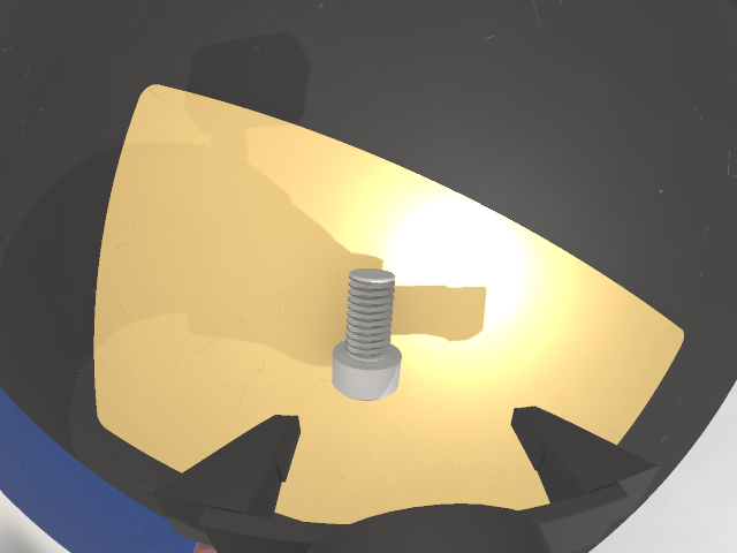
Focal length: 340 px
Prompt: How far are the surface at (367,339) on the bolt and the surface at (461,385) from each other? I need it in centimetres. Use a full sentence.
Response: The surface at (367,339) on the bolt and the surface at (461,385) are 6.8 centimetres apart.

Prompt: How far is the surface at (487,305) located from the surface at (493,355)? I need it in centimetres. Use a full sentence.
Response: The Euclidean distance from the surface at (487,305) to the surface at (493,355) measures 2.9 centimetres.

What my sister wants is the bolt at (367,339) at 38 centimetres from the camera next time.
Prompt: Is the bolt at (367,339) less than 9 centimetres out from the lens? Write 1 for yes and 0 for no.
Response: 0

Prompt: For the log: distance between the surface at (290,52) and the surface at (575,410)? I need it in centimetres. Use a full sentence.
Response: The direct distance between the surface at (290,52) and the surface at (575,410) works out to 25.9 centimetres.

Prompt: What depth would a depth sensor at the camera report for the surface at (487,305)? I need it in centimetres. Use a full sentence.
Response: The surface at (487,305) has a depth from the camera of 15.7 centimetres.

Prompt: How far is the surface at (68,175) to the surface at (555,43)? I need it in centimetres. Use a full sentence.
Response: In the real scene, the surface at (68,175) and the surface at (555,43) are separated by 28.8 centimetres, point to point.

